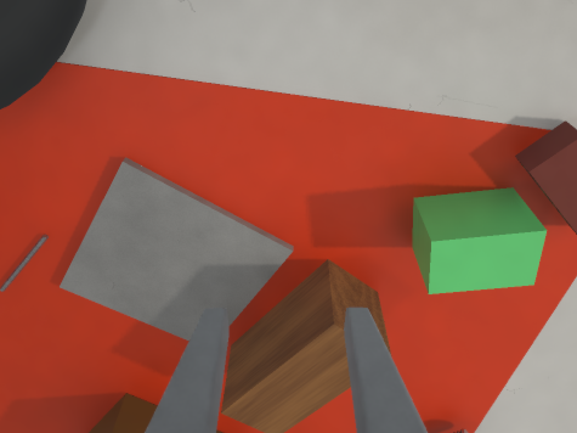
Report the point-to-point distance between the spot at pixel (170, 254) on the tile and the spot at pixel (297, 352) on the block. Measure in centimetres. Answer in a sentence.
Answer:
Going straight from the spot at pixel (170, 254) on the tile to the spot at pixel (297, 352) on the block covers 9cm.
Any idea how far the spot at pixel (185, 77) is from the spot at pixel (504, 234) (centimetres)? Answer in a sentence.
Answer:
Measured in 3D, the distance from the spot at pixel (185, 77) to the spot at pixel (504, 234) is 16cm.
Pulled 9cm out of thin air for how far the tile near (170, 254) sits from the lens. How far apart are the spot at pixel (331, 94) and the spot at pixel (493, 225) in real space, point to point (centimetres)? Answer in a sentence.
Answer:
Between the spot at pixel (331, 94) and the spot at pixel (493, 225), the distance is 10cm.
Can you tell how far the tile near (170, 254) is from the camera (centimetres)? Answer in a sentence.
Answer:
Measured from the camera, the tile near (170, 254) is 26cm away.
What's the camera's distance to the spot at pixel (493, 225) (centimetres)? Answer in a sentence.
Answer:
The spot at pixel (493, 225) sits 21cm from the camera.
